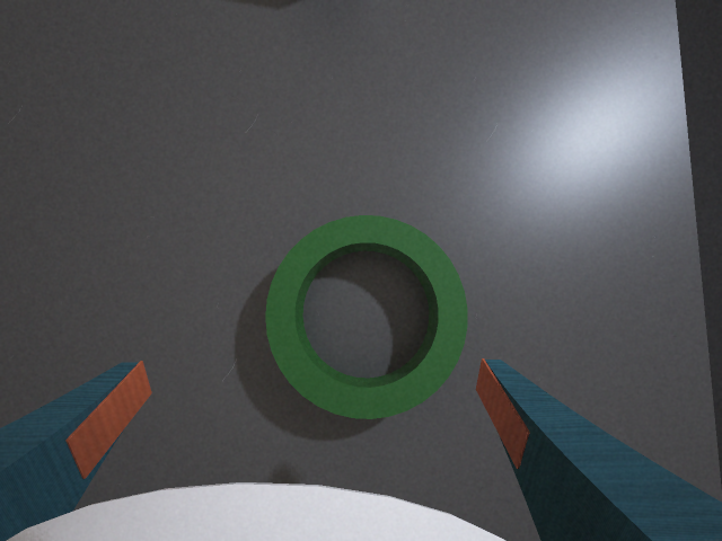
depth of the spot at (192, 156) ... 20.6cm
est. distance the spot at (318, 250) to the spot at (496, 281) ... 10.9cm
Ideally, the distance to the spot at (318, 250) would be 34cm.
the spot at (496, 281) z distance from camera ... 19.5cm
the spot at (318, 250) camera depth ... 17.4cm
